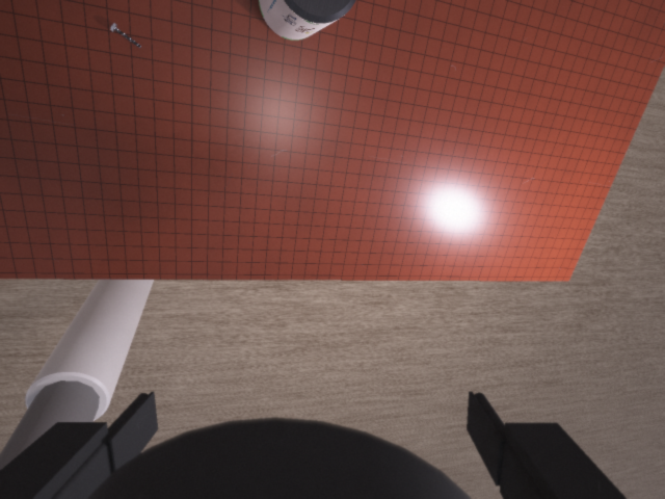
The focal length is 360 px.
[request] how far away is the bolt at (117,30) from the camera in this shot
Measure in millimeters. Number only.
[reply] 328
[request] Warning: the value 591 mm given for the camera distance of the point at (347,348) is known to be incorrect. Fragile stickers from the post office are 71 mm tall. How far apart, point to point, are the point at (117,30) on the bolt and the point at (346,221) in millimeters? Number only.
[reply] 306
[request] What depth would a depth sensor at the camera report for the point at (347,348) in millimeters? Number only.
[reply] 1494
